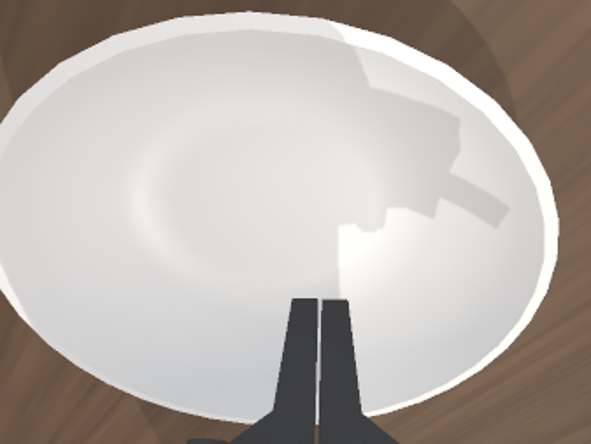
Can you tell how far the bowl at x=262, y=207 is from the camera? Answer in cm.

Approx. 16.1 centimeters.

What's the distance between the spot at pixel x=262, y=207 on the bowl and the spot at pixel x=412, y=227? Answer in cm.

Approx. 4.6 centimeters.

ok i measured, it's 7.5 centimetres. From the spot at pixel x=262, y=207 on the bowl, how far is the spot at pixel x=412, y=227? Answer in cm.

7.5 centimeters.

